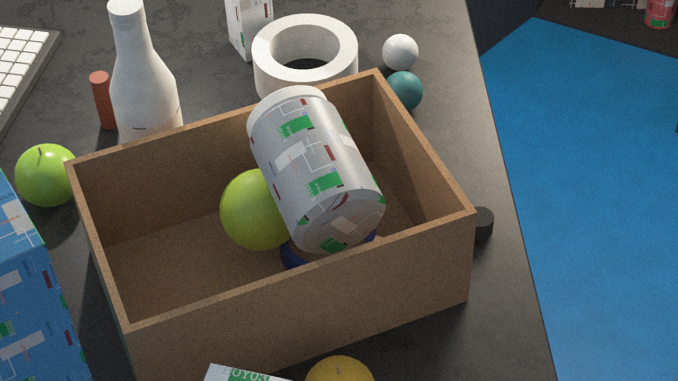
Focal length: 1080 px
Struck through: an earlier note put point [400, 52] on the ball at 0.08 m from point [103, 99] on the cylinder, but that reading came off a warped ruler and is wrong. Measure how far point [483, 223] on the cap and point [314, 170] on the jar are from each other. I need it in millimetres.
215mm

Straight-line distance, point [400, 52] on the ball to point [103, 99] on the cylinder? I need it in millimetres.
318mm

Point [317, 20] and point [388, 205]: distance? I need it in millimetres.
247mm

